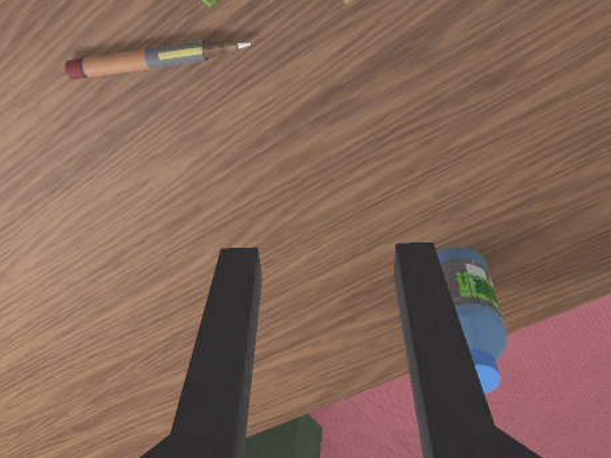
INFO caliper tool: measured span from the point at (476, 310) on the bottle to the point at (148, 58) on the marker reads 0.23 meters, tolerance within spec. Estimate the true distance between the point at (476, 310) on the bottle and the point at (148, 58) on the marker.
0.23 meters

